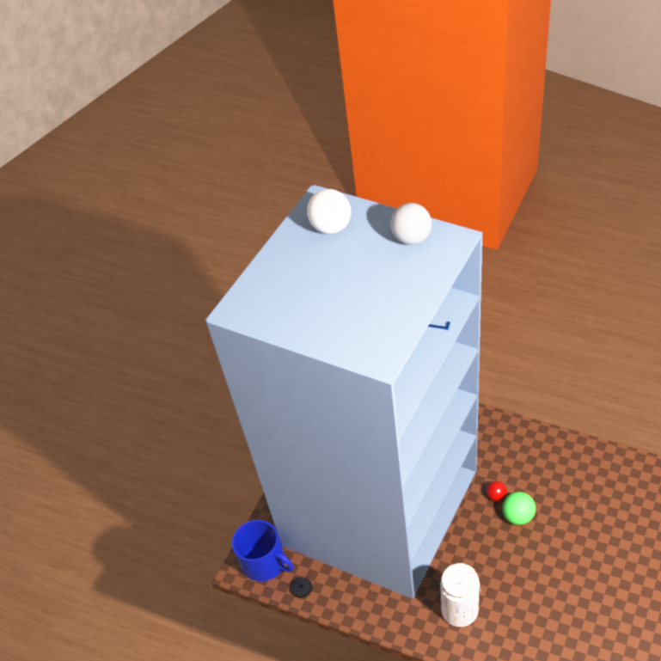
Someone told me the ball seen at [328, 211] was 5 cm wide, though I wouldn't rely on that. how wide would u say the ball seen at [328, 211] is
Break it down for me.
Depth ≈ 137.7 cm
Edge pixels: (310, 202), (347, 220)
Apparent size = √((347 - 310)² + (220 - 202)²) = 41 px
Focal length ≈ 910 px
Actual size = depth · apparent size / focal length = 137.7 · 41 / 910 = 6.2 cm
